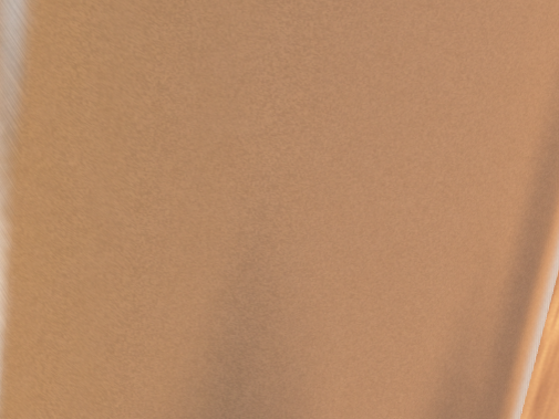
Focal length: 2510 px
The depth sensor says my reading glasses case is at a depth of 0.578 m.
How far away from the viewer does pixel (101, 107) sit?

The z-distance from the camera to pixel (101, 107) is 0.268 m.

